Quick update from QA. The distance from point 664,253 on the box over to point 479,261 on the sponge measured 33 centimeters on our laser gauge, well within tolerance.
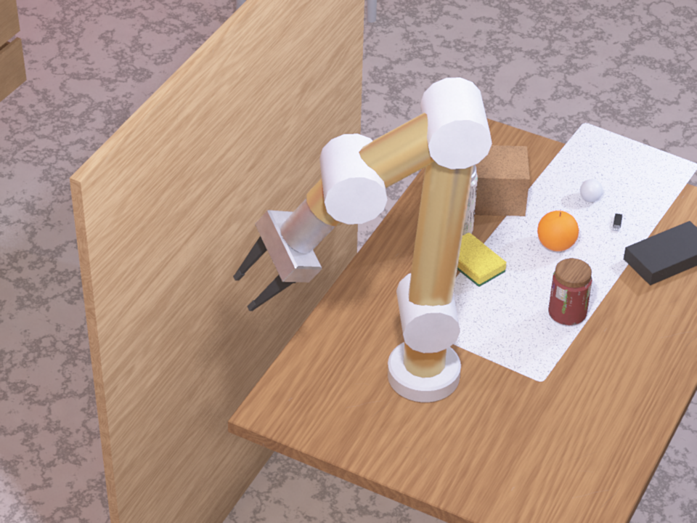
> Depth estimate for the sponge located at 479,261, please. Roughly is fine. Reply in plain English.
The sponge located at 479,261 is at a depth of 307 centimeters.
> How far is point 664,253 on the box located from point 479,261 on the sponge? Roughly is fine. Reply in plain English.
The Euclidean distance from point 664,253 on the box to point 479,261 on the sponge measures 33 centimeters.
